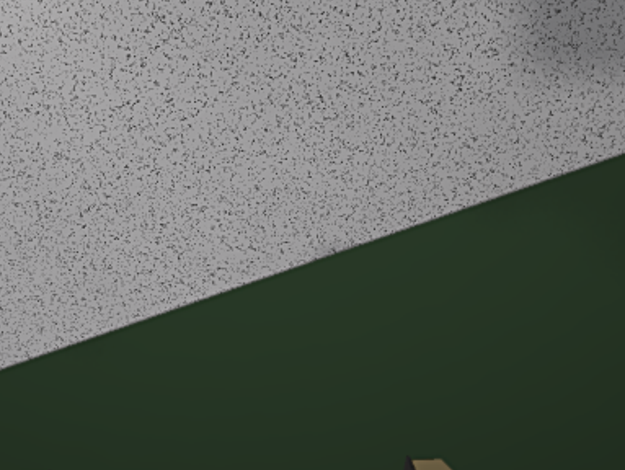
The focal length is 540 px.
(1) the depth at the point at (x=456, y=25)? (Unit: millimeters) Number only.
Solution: 224
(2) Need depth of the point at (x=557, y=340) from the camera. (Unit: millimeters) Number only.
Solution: 1160
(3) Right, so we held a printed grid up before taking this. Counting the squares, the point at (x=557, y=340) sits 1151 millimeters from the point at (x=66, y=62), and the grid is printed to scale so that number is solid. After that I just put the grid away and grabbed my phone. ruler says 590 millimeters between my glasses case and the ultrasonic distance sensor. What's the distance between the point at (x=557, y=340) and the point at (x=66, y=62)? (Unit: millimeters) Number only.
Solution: 1151
